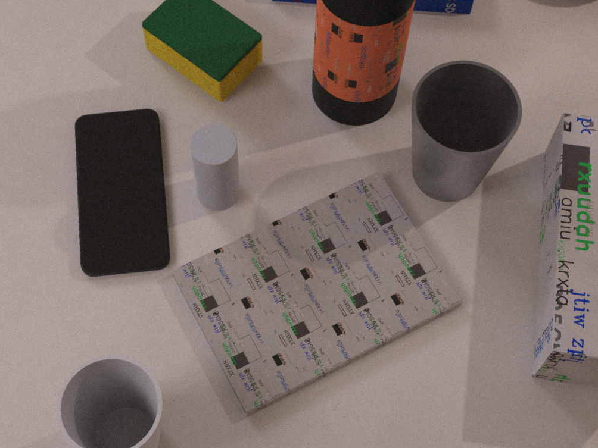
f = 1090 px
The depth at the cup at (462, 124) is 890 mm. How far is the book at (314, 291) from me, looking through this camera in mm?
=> Measured from the camera, the book at (314, 291) is 849 mm away.
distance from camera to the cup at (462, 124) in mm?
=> The z-distance from the camera to the cup at (462, 124) is 890 mm.
